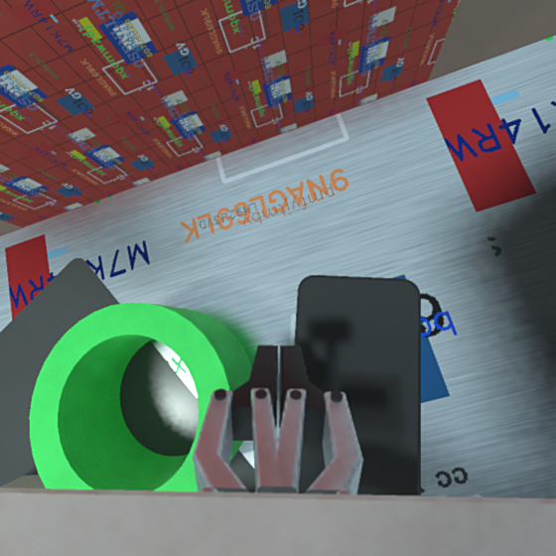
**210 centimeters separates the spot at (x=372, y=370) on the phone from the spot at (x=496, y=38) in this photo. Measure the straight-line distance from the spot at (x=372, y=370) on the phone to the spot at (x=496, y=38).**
The 3D distance between the spot at (x=372, y=370) on the phone and the spot at (x=496, y=38) comes to 210 centimeters.

